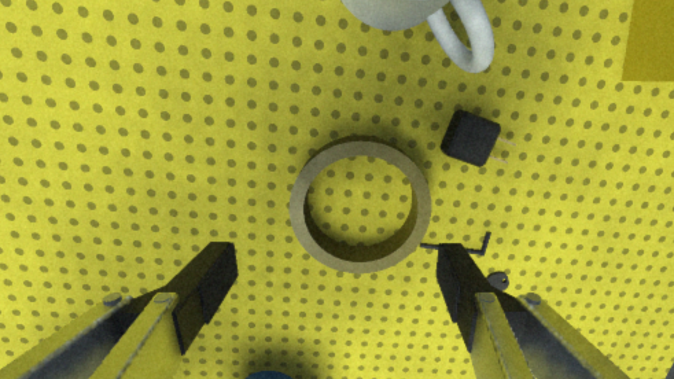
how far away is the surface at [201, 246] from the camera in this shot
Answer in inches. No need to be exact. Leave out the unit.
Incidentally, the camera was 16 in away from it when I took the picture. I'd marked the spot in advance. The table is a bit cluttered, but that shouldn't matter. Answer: 16
